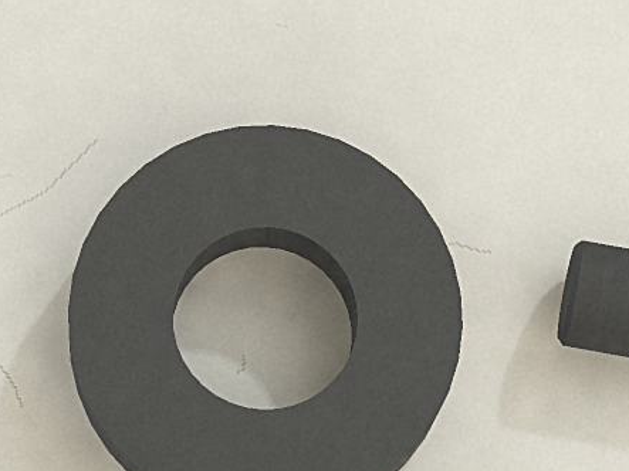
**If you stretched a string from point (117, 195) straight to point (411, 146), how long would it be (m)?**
roughly 0.057 m

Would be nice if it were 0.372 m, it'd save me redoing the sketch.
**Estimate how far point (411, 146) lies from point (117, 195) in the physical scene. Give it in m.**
roughly 0.057 m

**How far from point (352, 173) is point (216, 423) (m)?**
roughly 0.05 m

